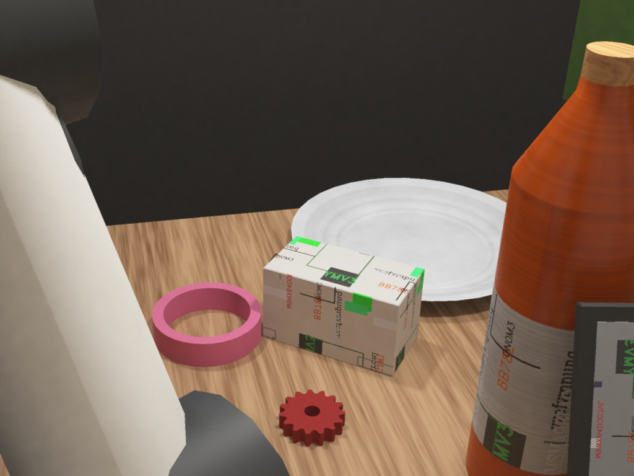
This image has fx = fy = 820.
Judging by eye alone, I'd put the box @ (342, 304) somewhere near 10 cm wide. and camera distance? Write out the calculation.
Actual size ≈ 9.3 cm
Edges: (326, 355), (353, 251)
Size in the image = √((353 - 326)² + (355 - 251)²) = 107 px
Distance = focal length × actual size / size in the image = 820 × 9.3 / 107 = 71.3 cm
